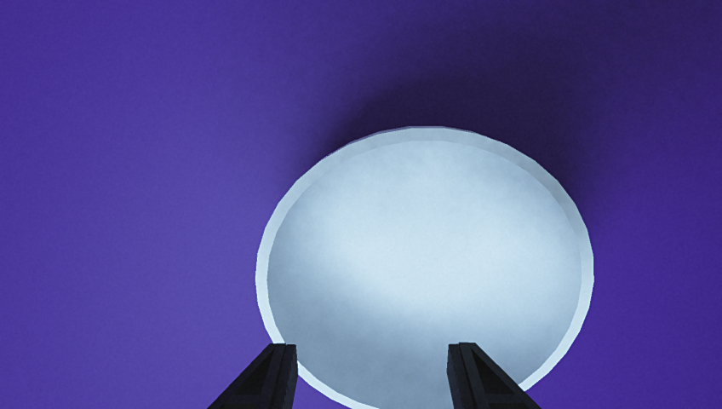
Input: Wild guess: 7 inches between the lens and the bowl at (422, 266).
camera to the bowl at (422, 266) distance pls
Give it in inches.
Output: Estimated at 6.1 inches.
